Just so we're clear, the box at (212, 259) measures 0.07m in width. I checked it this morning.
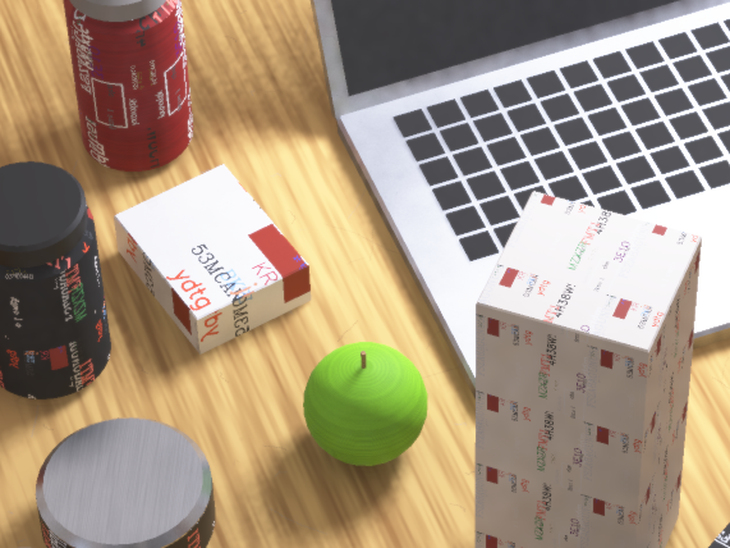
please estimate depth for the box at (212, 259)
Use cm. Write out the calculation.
Actual size ≈ 7.0 cm (your figure)
Endpoints: (158, 300), (266, 215)
Size in the image = sqrt((266 - 158)^2 + (300 - 215)^2) = 137 px
Focal length ≈ 3120 px
Depth = focal length * actual size / size in the image = 3120 * 7.0 / 137 = 159.4 cm
